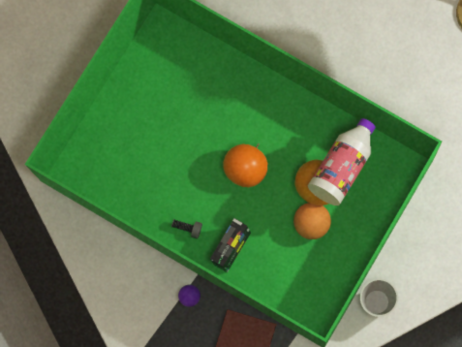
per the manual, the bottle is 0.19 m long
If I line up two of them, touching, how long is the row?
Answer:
0.38 m
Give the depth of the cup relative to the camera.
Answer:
about 3.25 m
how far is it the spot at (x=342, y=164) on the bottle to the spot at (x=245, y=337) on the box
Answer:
about 0.43 m
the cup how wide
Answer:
about 0.08 m
